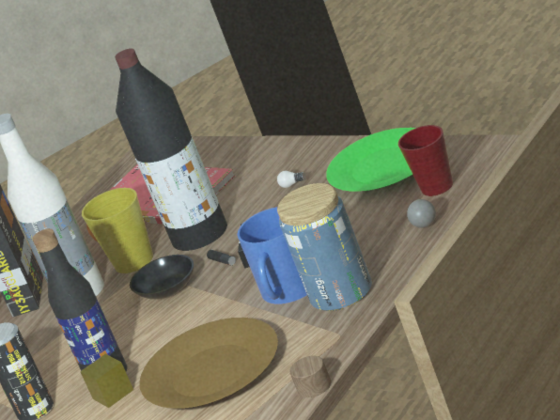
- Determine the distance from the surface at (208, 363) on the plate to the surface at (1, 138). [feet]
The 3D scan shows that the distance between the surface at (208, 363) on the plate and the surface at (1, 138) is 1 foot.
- That's given as 1 foot.
